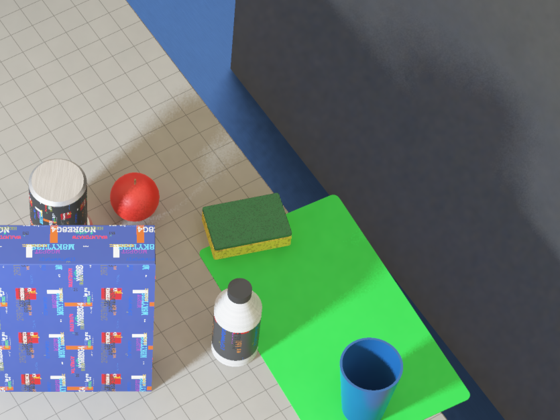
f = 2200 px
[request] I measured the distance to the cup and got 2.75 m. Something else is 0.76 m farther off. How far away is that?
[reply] 3.51 m
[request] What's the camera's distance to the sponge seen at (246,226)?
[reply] 2.88 m
